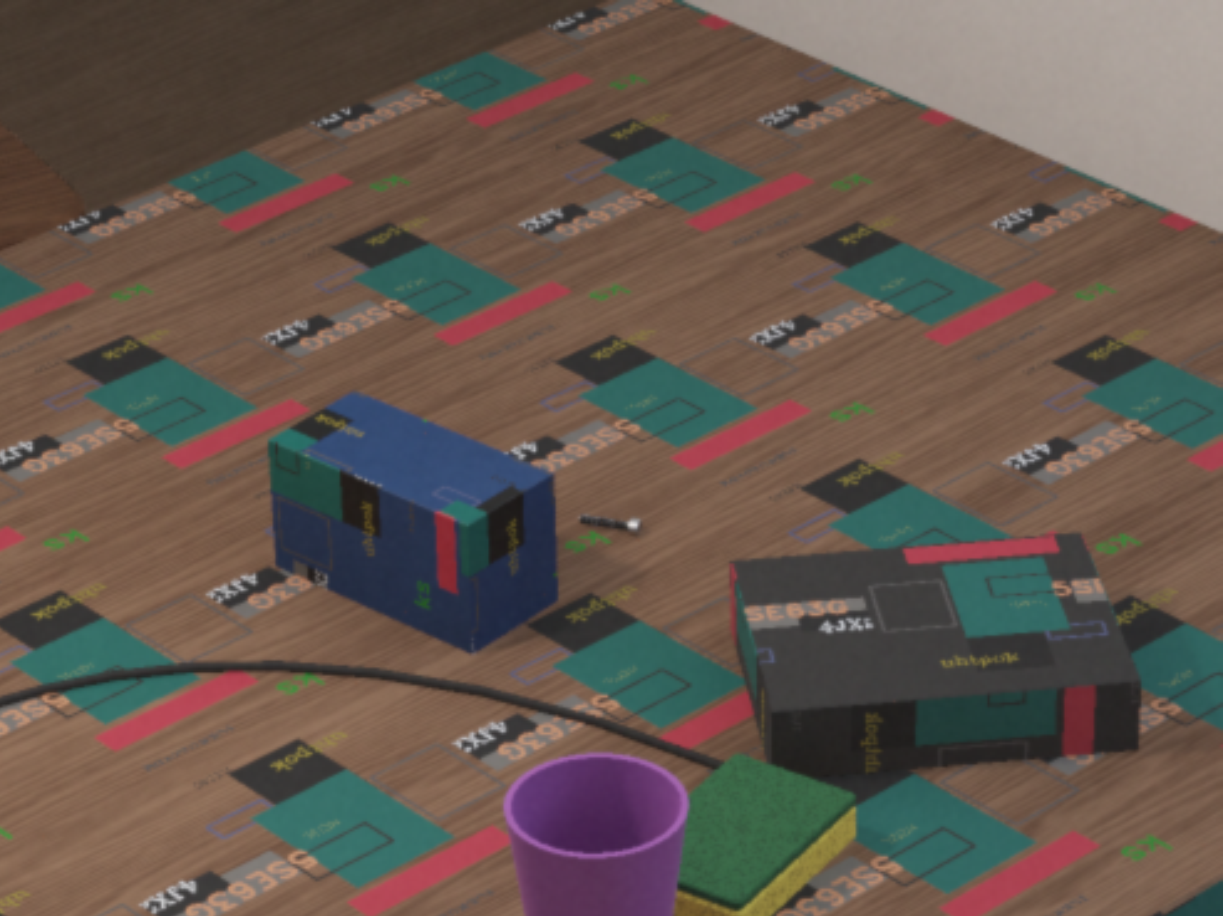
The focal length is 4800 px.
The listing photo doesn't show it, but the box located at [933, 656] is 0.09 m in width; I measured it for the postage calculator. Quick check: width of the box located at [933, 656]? 0.09 m
